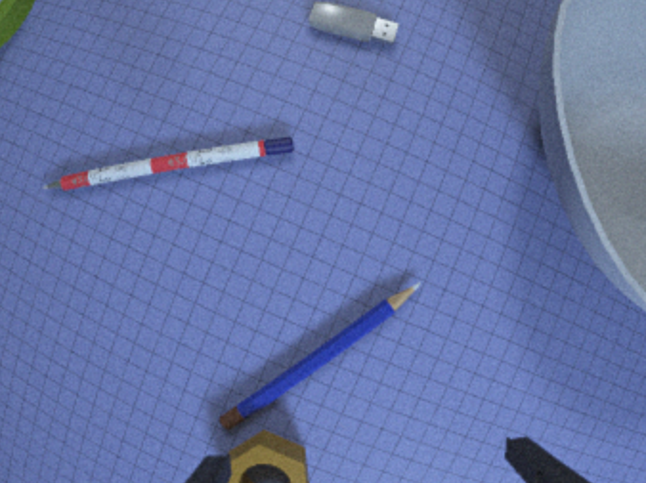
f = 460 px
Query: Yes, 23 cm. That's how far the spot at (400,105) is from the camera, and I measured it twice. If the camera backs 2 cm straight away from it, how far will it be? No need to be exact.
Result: Going by the figure you gave, it's 25 cm.
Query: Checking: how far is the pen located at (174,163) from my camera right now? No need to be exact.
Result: The distance between the lens and the pen located at (174,163) is 22 cm.
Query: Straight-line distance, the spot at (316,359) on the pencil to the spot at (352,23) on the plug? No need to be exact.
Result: A string stretched from the spot at (316,359) on the pencil to the spot at (352,23) on the plug would measure 17 cm.
